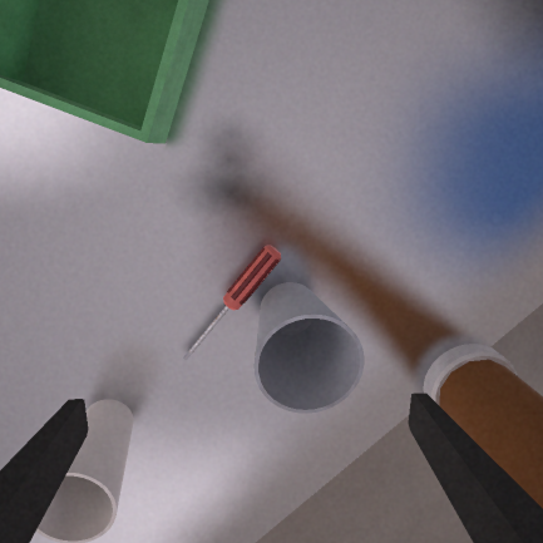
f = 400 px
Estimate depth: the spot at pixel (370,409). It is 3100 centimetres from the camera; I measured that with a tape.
It looks closer to 43.3 centimetres, so I'd double-check that 3100 centimetres.
